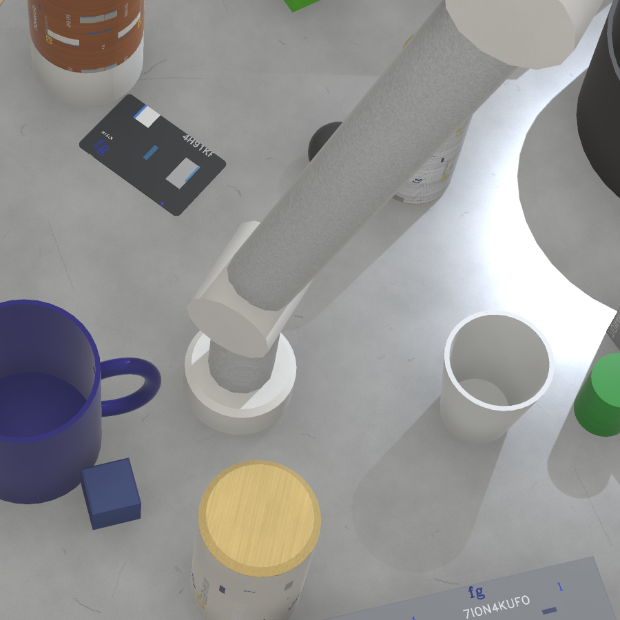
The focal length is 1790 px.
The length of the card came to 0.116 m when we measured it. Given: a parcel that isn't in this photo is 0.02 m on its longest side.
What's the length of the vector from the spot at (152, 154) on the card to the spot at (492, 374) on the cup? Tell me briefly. Straight line: 0.365 m.
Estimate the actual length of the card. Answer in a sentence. It's 0.116 m long.
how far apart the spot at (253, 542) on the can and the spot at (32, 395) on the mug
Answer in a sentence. I get 0.298 m.
